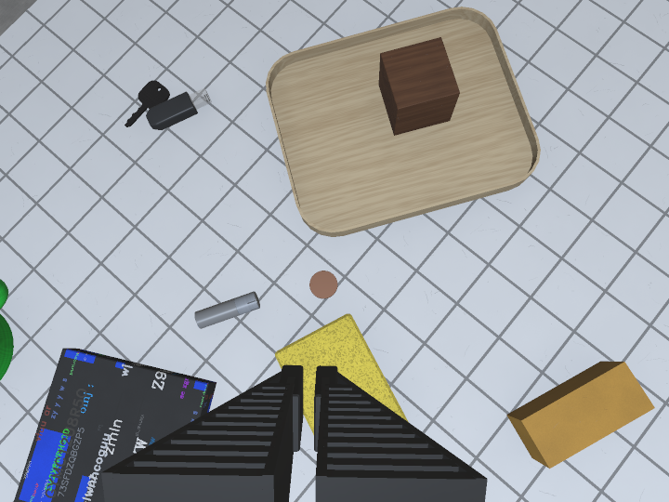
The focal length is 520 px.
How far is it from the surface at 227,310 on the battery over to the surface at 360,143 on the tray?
17.6 centimetres
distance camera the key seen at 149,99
45.9 centimetres
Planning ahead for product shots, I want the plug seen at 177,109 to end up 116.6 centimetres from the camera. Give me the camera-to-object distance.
44.4 centimetres
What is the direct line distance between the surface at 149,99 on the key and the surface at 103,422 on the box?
27 centimetres
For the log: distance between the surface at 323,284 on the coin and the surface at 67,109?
28.1 centimetres
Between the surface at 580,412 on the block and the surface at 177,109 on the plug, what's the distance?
39.1 centimetres
